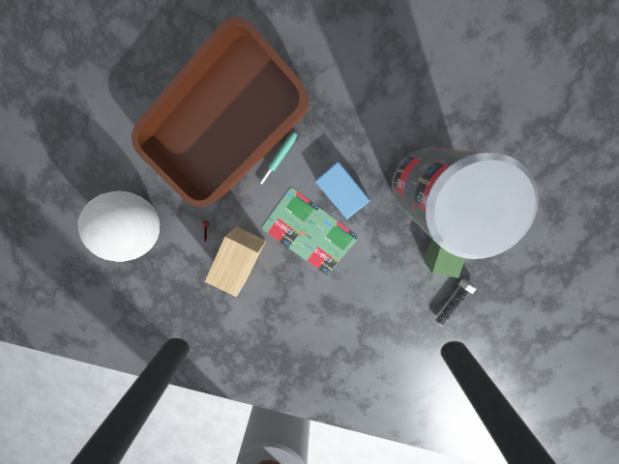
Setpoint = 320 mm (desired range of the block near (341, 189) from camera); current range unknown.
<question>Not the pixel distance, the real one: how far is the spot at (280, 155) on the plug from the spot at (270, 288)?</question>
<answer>It's about 144 mm.</answer>
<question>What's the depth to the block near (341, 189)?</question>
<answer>I'd estimate 298 mm.</answer>
